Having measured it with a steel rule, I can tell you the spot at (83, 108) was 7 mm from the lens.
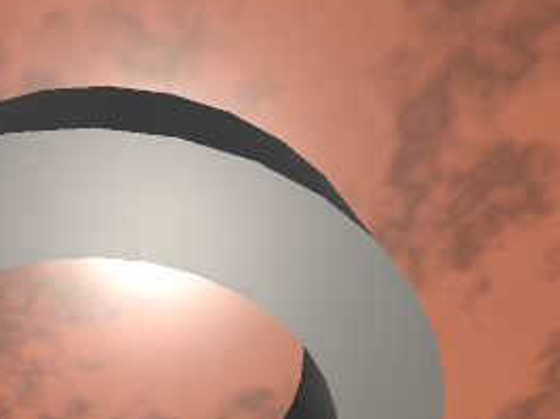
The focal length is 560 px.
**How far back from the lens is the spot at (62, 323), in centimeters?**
It's about 9.6cm away.

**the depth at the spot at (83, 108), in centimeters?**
It looks closer to 7cm, so I'd double-check that 7 mm.

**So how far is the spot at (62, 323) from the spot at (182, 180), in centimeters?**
Around 4.8cm, point to point.

